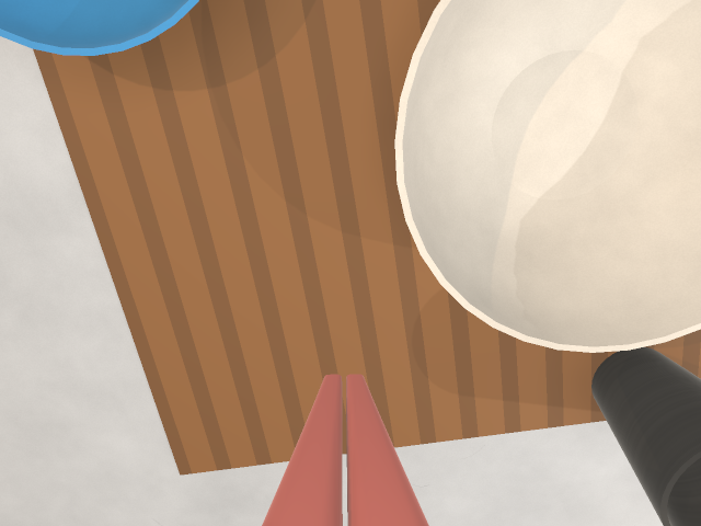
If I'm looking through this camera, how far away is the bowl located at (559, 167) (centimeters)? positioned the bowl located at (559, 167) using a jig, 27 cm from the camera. 27 cm
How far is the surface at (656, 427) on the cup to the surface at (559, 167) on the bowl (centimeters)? 14.1 cm
